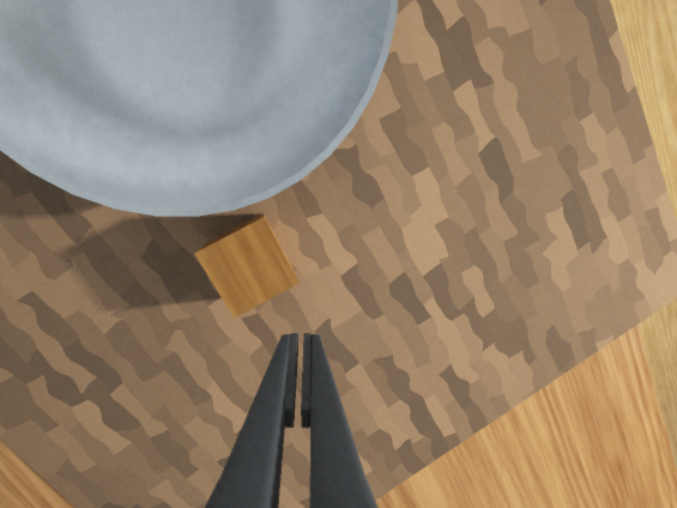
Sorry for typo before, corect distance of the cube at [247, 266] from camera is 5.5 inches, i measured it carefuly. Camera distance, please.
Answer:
5.5 inches
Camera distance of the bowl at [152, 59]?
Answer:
about 5.7 inches
